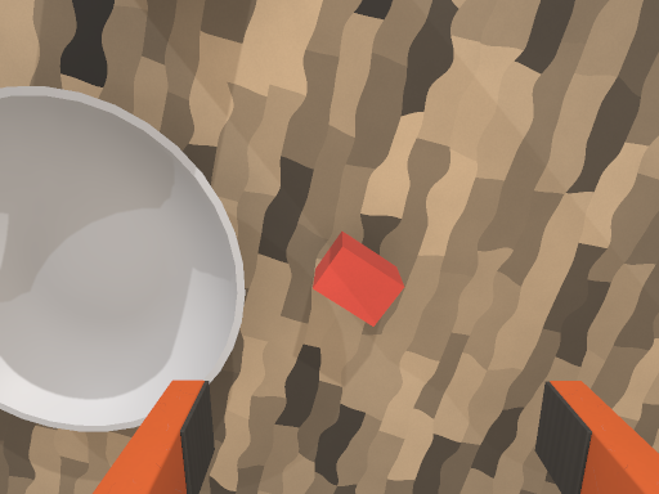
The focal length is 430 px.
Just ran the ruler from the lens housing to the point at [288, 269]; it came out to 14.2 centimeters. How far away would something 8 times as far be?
113.6 centimeters.

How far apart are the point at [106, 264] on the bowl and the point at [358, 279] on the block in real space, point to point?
Approx. 8.2 centimeters.

